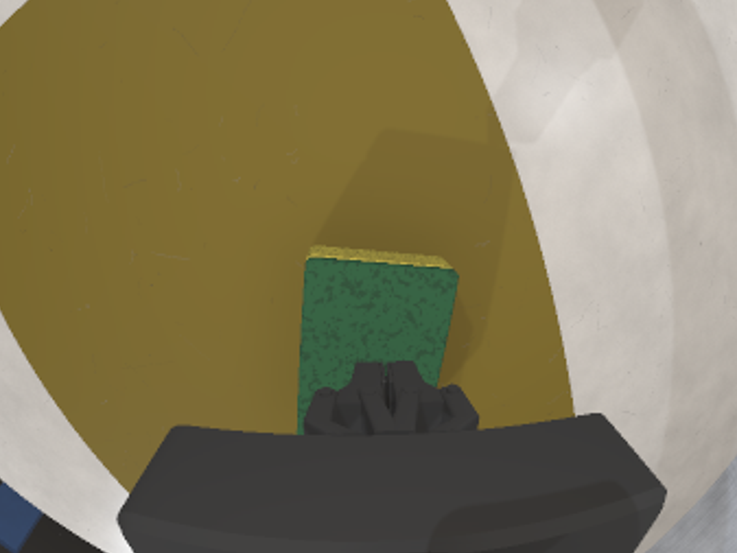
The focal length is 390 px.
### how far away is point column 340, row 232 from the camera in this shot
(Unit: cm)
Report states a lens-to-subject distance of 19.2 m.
About 19.2 centimetres, going by the photo. Is 19.2 m a typo?

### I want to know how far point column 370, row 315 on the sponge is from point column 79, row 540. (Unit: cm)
274.3 centimetres

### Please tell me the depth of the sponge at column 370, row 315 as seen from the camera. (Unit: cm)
17.6 centimetres

